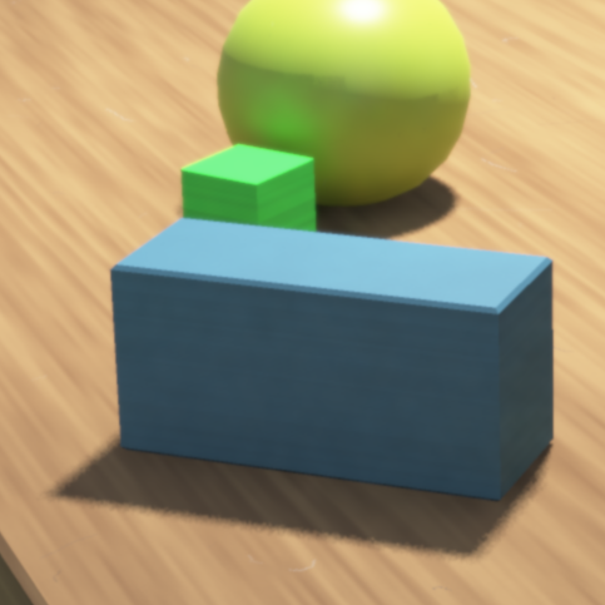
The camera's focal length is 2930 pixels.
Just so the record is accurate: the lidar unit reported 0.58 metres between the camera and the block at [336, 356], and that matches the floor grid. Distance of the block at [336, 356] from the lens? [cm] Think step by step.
Distance ≈ 58.0 cm (as stated)
No estimate is needed, so the answer is 58.0 cm.
